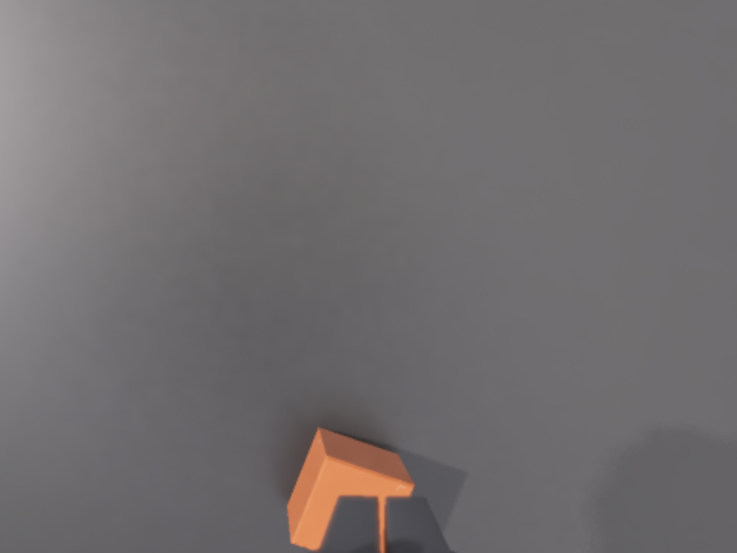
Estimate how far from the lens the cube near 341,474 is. 0.204 m
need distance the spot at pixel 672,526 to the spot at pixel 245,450 0.147 m
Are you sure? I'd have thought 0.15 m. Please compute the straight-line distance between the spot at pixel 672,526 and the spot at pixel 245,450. 0.147 m
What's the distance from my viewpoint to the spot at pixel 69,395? 0.218 m
